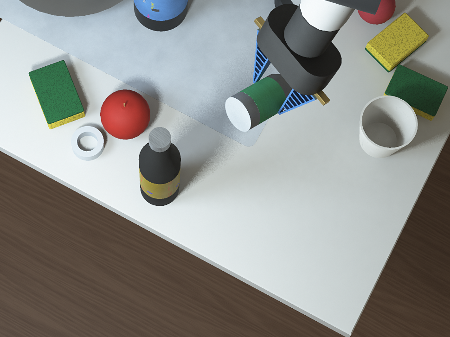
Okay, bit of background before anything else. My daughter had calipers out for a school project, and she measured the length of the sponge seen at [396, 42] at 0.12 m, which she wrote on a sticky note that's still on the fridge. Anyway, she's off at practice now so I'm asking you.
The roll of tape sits 2.24 m from the camera.
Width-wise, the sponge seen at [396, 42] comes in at 0.08 m.
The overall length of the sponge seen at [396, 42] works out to 0.12 m.
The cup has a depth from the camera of 2.26 m.
